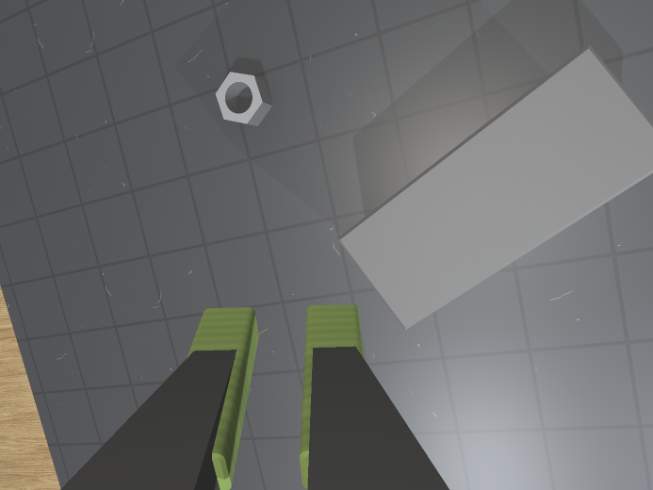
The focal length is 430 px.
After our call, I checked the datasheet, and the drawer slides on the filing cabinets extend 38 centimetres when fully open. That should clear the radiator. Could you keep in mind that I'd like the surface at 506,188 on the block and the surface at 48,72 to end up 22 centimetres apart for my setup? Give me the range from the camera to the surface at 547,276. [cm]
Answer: 21.8 cm
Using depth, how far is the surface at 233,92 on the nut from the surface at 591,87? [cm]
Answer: 17.8 cm
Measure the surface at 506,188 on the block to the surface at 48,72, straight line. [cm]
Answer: 30.2 cm
